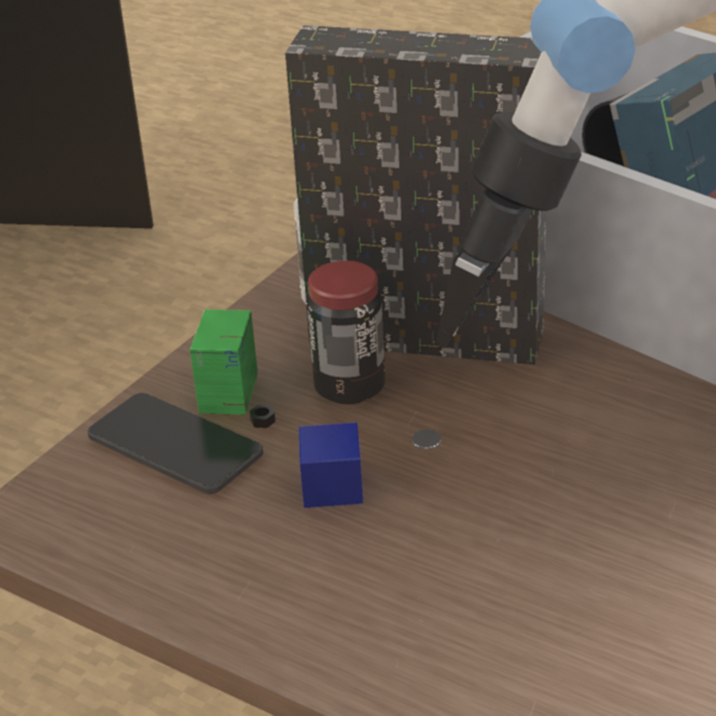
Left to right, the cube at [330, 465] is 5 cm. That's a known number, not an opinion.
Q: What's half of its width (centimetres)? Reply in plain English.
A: That comes to 2.5 cm.
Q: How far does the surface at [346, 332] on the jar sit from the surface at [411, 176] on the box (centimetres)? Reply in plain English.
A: I get 15.3 cm.
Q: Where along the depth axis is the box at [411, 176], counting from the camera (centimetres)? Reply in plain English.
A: The depth is 135.8 cm.
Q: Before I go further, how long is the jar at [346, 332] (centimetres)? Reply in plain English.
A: It's 13.4 cm long.
